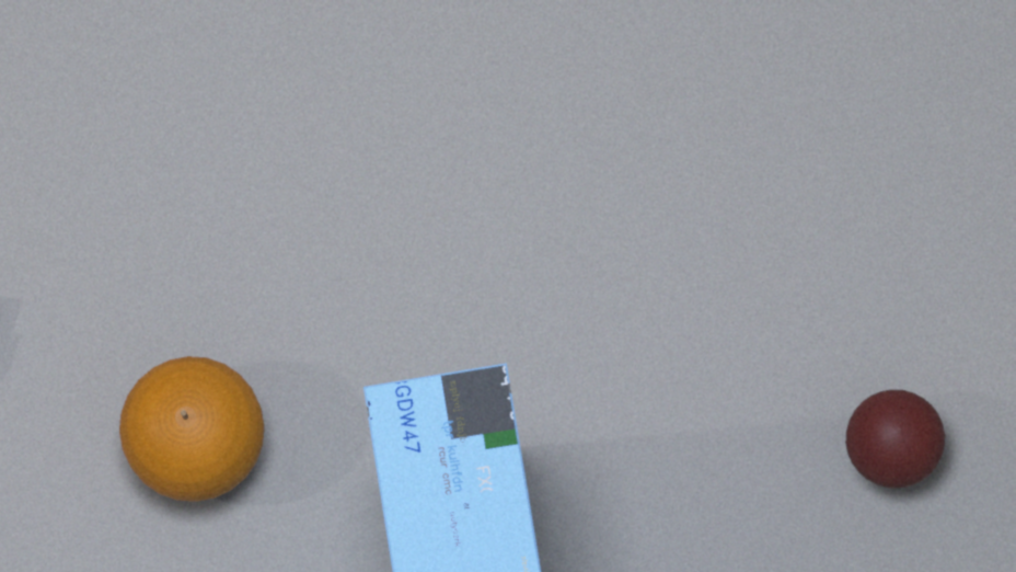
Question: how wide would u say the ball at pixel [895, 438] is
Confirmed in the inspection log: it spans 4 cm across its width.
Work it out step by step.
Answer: Physical size = 4.0 cm (as stated)
No estimate is needed, so the answer is 4.0 cm.
